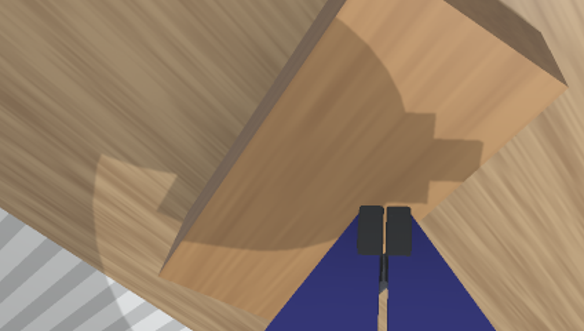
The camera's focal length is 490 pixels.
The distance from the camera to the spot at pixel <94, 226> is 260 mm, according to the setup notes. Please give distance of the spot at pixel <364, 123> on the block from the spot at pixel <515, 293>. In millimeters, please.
156
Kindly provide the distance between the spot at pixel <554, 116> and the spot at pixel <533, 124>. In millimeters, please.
8
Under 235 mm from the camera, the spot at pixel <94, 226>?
no
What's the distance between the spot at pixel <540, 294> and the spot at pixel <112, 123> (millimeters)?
218
